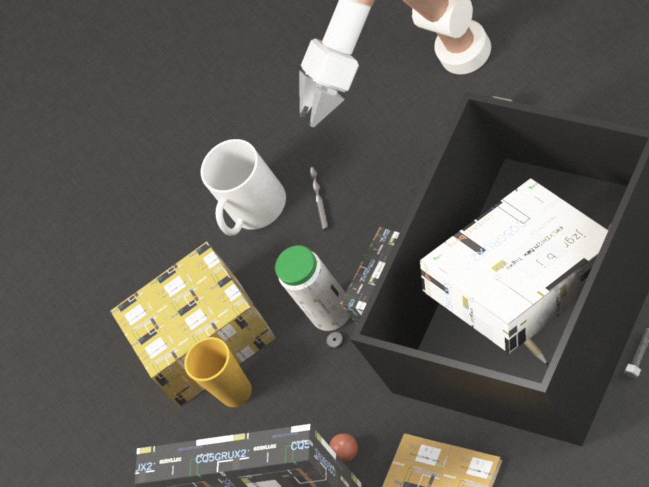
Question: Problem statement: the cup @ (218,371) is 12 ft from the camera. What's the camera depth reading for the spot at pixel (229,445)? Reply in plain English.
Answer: 11.2 ft.

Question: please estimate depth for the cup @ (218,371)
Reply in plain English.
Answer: That's 12 ft.

